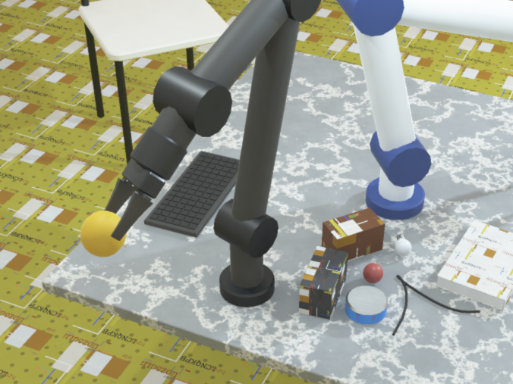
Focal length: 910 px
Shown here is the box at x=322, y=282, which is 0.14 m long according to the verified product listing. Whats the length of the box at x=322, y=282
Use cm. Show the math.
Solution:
Physical size ≈ 14.0 cm, as given
No estimate is needed, so the answer is 14.0 cm.
